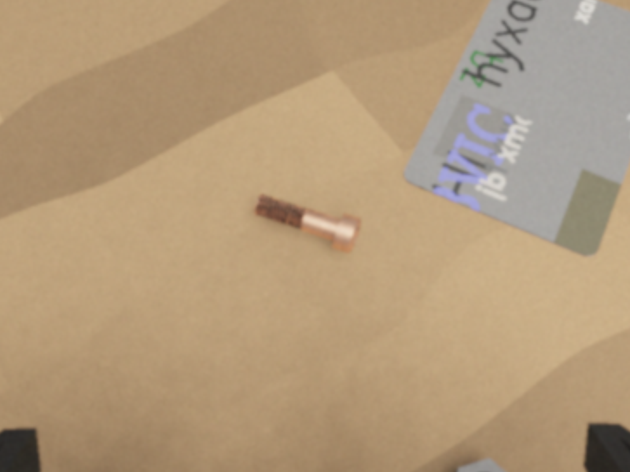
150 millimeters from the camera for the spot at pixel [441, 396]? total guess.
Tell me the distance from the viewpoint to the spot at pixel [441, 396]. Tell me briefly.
The depth of the spot at pixel [441, 396] is 205 millimeters.
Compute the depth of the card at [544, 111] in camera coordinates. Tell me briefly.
The card at [544, 111] has a depth from the camera of 243 millimeters.
